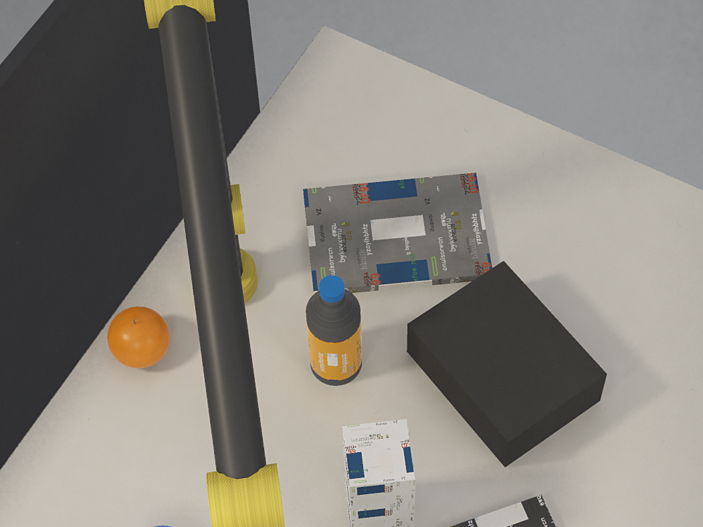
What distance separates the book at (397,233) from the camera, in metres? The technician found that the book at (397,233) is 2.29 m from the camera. According to the information above, 2.29 m.
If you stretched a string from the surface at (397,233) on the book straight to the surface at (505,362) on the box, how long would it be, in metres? It comes to 0.28 m.
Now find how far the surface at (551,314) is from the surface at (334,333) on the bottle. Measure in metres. It comes to 0.29 m.
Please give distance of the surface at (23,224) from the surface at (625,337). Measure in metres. It comes to 0.83 m.
